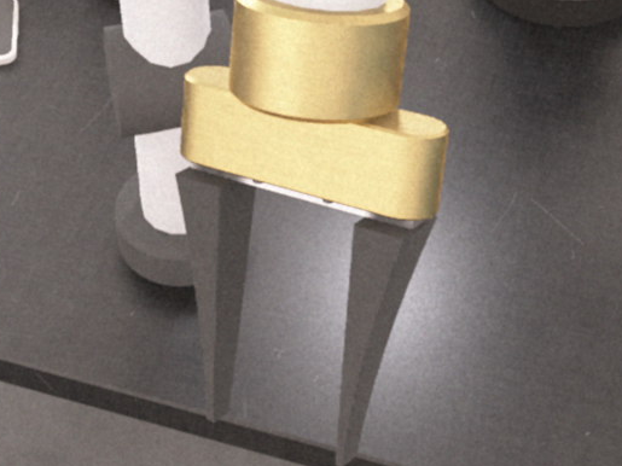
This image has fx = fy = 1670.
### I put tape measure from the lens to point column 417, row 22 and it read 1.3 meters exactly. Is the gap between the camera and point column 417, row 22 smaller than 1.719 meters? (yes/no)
Yes

